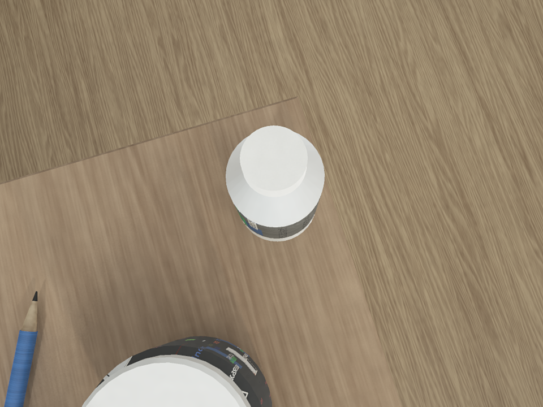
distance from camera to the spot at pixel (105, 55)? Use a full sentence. Measured from the camera, the spot at pixel (105, 55) is 49.1 in away.
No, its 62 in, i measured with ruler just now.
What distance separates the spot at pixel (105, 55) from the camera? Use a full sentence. Measured from the camera, the spot at pixel (105, 55) is 62 in away.
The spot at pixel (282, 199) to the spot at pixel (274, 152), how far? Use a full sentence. A string stretched from the spot at pixel (282, 199) to the spot at pixel (274, 152) would measure 1.2 in.
